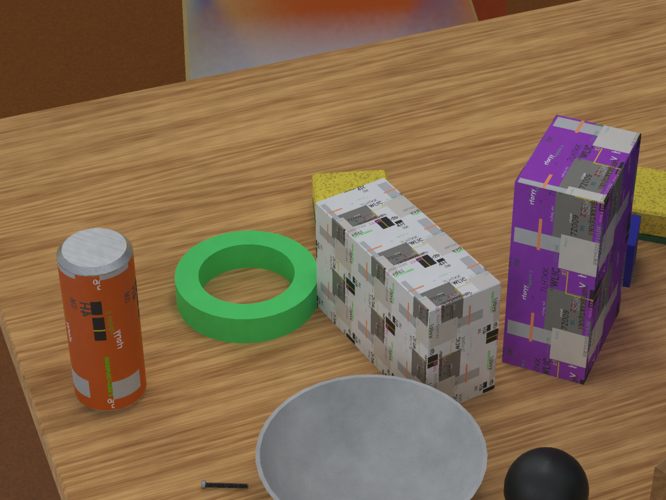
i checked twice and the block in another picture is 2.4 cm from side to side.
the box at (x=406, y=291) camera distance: 116.1 cm
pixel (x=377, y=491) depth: 113.9 cm
